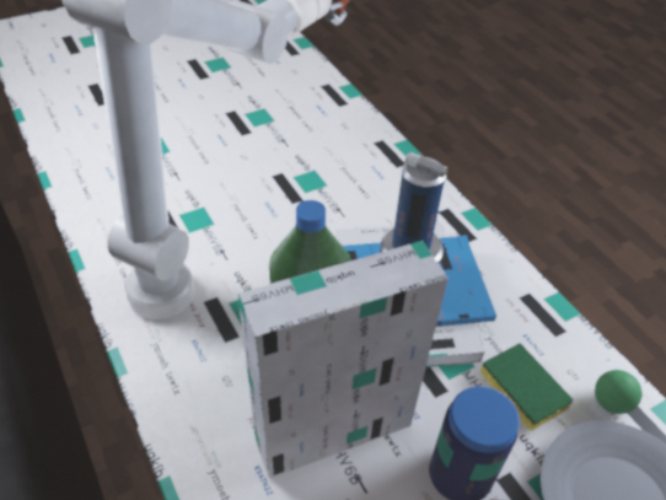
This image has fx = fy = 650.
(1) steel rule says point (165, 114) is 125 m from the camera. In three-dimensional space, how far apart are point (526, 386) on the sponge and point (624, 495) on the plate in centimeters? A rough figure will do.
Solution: ~17 centimeters
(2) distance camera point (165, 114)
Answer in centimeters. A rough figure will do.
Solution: That 125 m doesn't fit this picture. I'd estimate 125 centimeters.
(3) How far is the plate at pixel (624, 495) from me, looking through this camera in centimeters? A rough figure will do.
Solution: ~77 centimeters
